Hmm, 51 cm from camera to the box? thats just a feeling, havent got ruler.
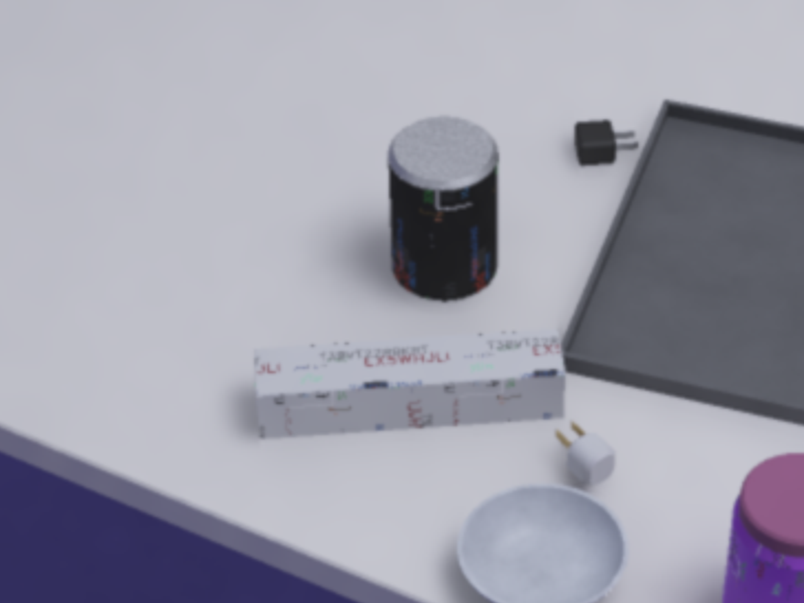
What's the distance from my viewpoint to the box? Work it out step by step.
Actual span ≈ 5.8 cm
Endpoints: (407, 338), (413, 426)
Span in the image = √((413 - 407)² + (426 - 338)²) = 88 px
Focal length ≈ 2460 px
Depth = focal length × actual span / span in the image = 2460 × 5.8 / 88 = 162.1 cm
